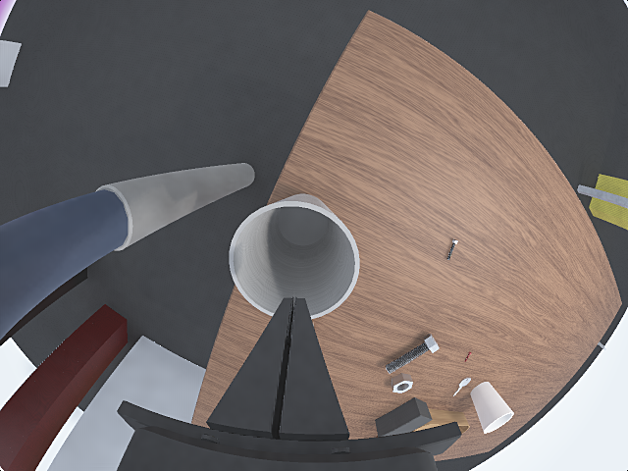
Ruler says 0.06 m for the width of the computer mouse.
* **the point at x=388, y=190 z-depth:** 0.25 m.
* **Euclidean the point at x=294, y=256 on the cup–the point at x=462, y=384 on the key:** 0.42 m.
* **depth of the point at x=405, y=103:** 0.22 m.
